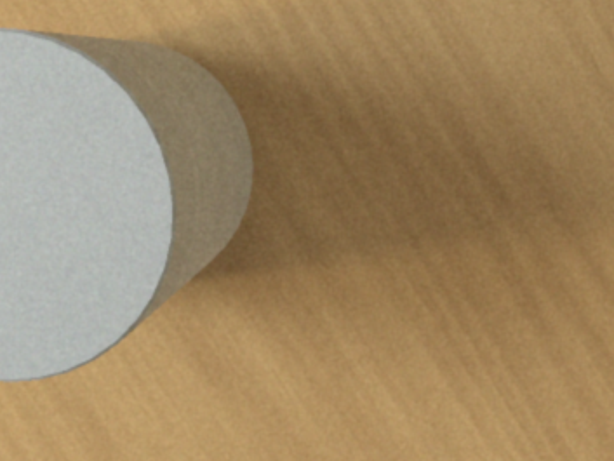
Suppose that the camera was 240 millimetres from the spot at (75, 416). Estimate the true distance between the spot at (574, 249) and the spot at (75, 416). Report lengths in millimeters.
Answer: 118 millimetres.
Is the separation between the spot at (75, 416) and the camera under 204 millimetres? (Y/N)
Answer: N.
